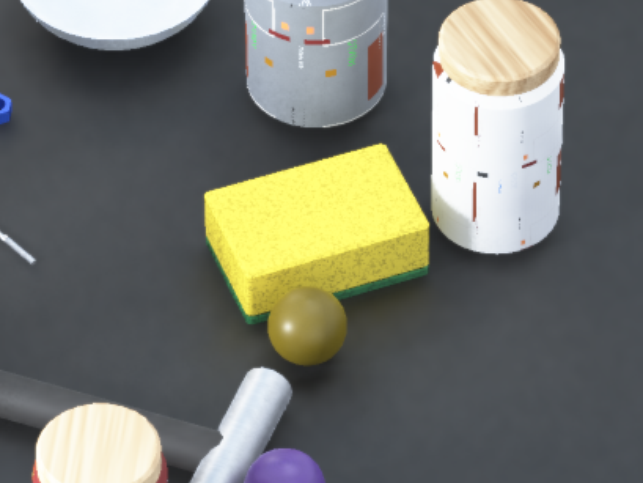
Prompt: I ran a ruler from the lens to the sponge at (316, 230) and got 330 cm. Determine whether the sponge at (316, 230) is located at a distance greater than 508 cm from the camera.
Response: no

